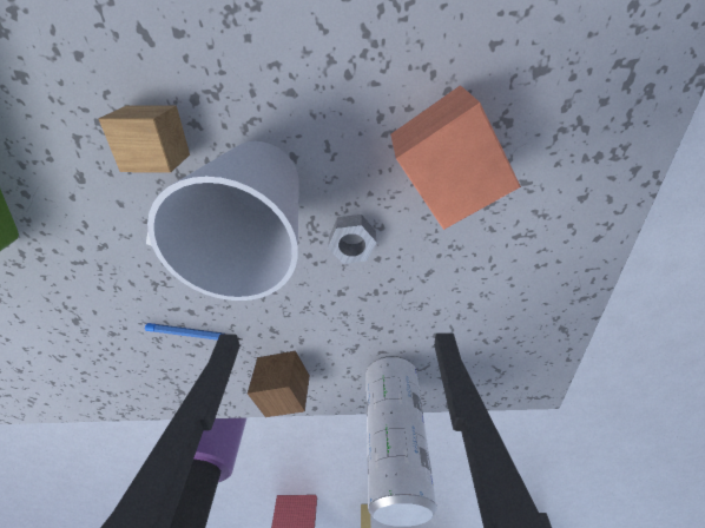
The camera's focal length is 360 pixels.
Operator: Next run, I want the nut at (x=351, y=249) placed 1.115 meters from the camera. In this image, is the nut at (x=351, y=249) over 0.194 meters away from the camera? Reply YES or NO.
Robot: YES
